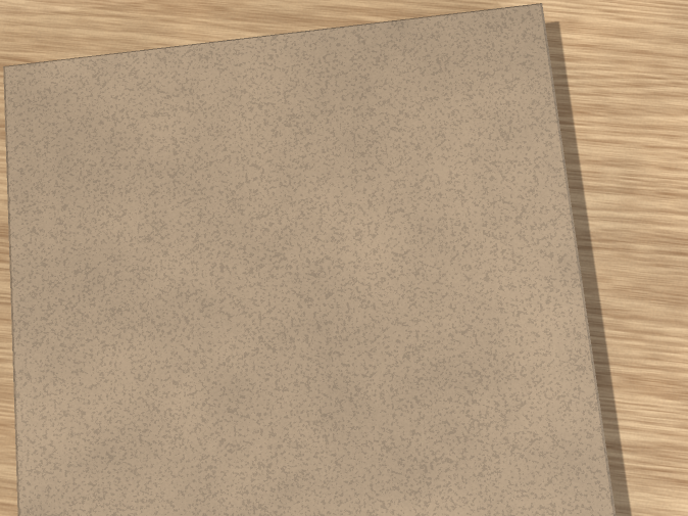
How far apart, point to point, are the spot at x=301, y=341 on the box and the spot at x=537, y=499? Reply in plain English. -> roughly 8.5 cm
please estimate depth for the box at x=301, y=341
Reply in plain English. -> Looks like 55.6 cm.
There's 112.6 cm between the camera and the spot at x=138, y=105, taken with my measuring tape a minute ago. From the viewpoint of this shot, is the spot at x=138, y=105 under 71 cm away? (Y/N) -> N
